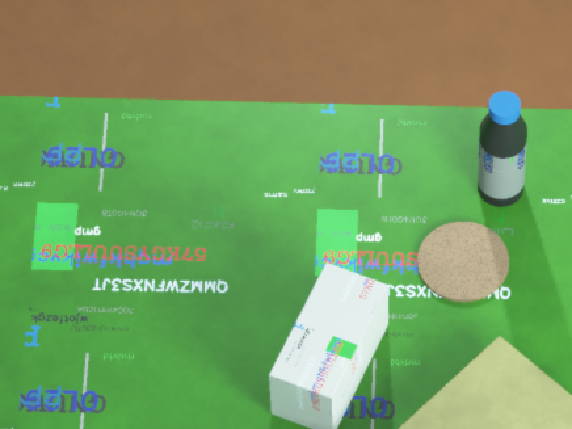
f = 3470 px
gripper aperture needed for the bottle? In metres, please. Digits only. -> 0.04
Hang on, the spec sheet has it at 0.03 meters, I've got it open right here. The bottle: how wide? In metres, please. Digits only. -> 0.03
